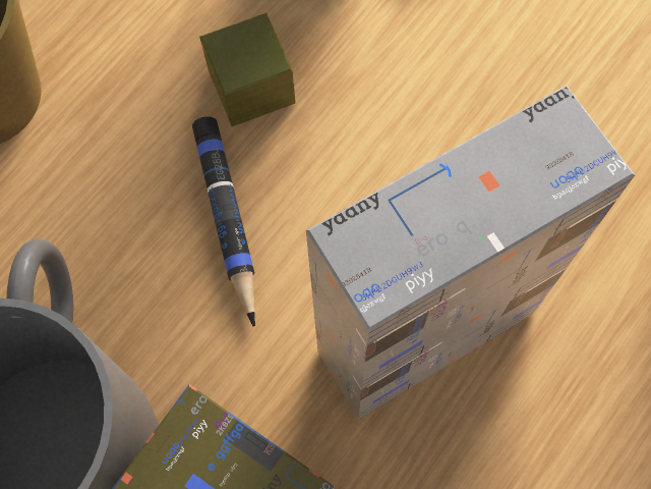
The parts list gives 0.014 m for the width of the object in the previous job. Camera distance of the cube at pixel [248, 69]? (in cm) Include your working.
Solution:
Actual size ≈ 3.7 cm
Endpoints: (213, 82), (285, 55)
Apparent size = √((285 − 213)² + (82 − 55)²) = 77 px
Focal length ≈ 950 px
Distance = focal length × actual size / apparent size = 950 × 3.7 / 77 = 45.6 cm
